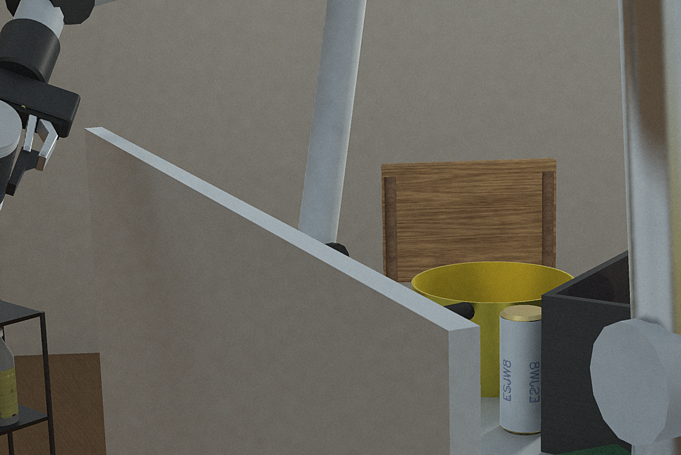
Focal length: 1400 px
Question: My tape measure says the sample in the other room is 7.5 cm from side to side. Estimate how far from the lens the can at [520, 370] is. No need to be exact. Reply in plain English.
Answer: The can at [520, 370] has a depth from the camera of 150 cm.

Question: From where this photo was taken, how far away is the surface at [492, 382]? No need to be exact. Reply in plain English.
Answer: The camera is separated from the surface at [492, 382] by 164 cm.

